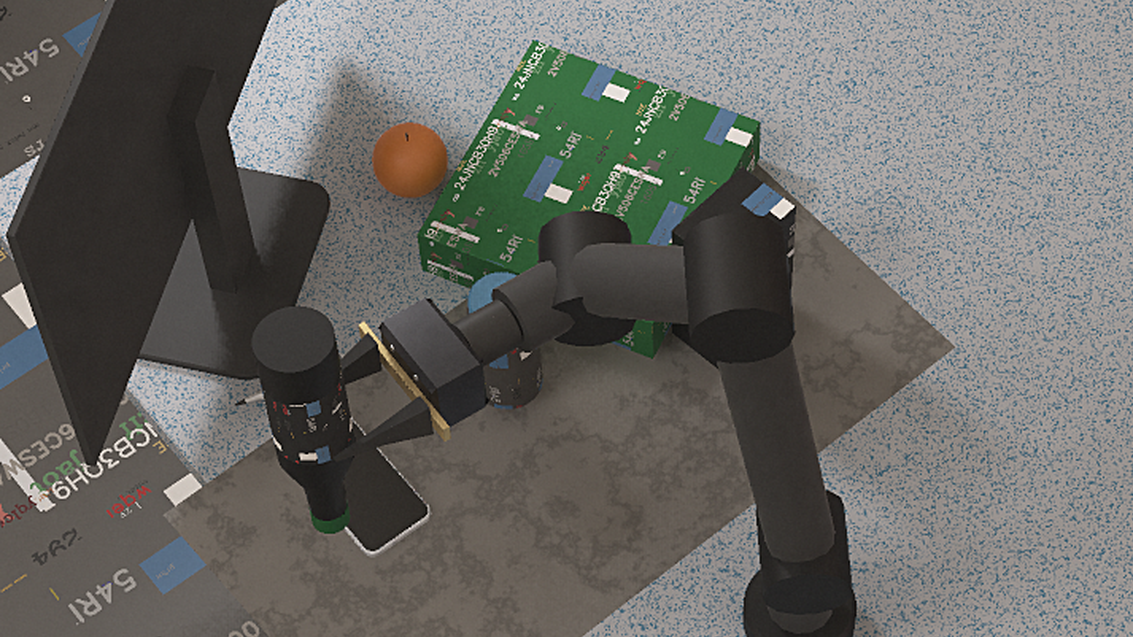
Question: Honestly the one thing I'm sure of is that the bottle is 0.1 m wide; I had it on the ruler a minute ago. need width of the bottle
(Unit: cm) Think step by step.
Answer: Physical size ≈ 10.0 cm, as given
No estimate is needed, so the answer is 10.0 cm.
